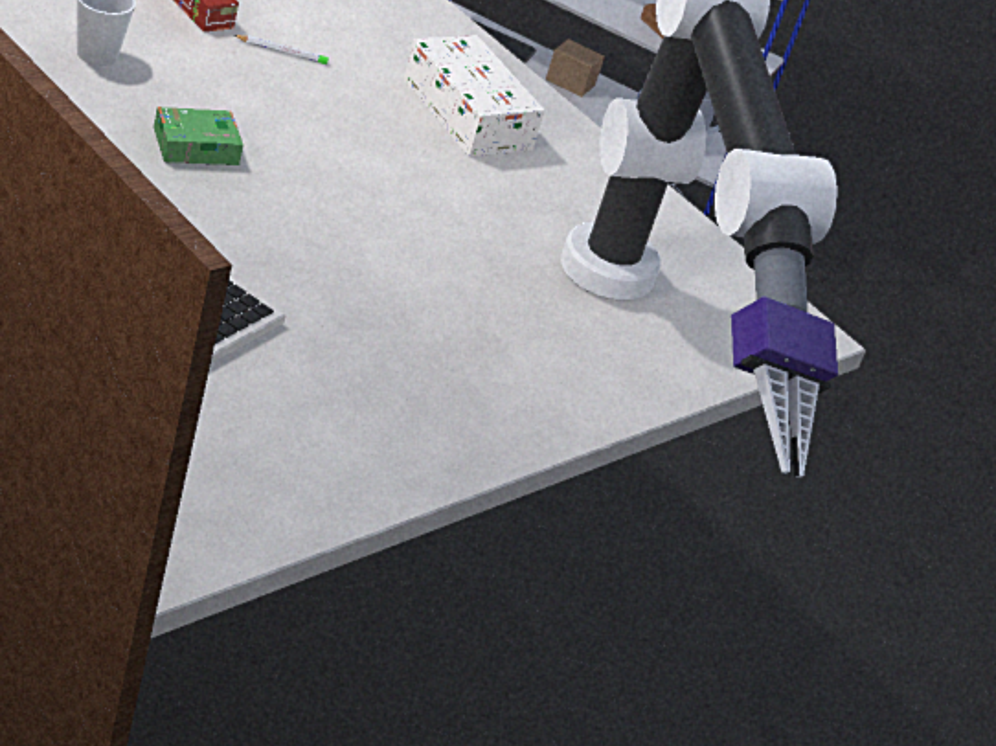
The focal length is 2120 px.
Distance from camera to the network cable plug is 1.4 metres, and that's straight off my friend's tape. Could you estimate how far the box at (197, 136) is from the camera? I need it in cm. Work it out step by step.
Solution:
Actual size ≈ 9.3 cm
Edge pixels: (156, 134), (239, 137)
Apparent size = √((239 - 156)² + (137 - 134)²) = 83 px
Distance from the camera = focal length × actual size / apparent size = 2120 × 9.3 / 83 = 237.5 cm
